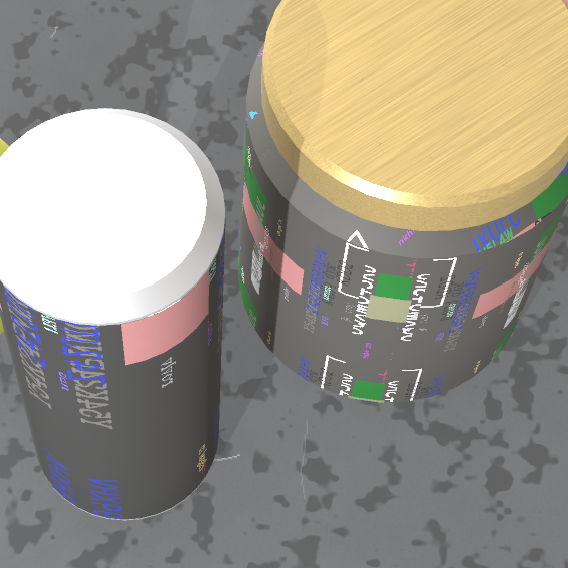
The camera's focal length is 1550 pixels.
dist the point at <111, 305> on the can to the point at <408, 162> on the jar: 8.3 centimetres
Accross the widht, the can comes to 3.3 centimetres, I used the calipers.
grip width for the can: 3.3 centimetres
